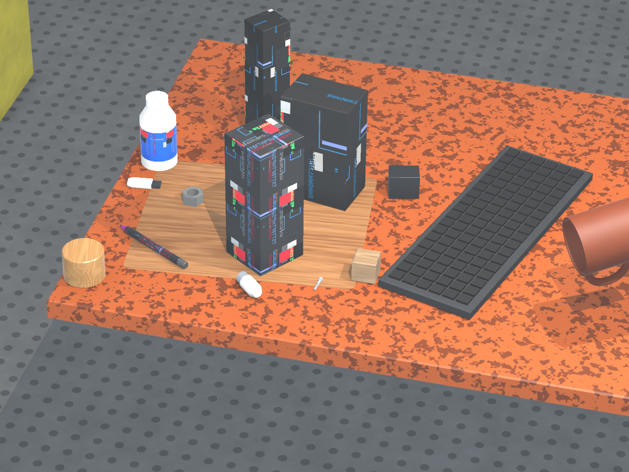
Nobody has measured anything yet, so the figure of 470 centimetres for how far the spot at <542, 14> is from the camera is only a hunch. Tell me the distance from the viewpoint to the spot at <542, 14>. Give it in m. It's roughly 4.61 m from the lens.
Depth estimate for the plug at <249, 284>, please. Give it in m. The depth is 2.63 m.
